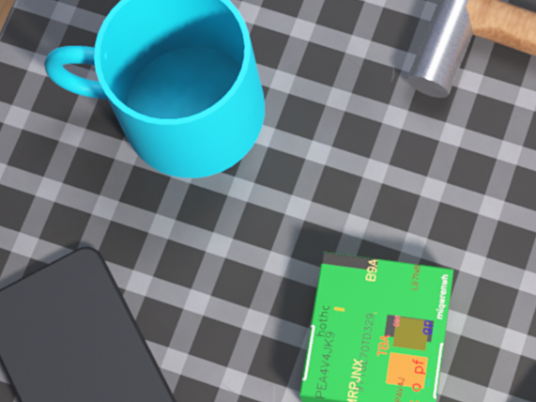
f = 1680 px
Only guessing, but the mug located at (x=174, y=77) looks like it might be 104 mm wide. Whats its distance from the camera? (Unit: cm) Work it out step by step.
Real span ≈ 11.6 cm
Edge pixels: (110, 13), (254, 141)
Span in the image = sqrt((254 - 110)^2 + (141 - 13)^2) = 193 px
Depth = focal length * real span / span in the image = 1680 * 11.6 / 193 = 101.0 cm
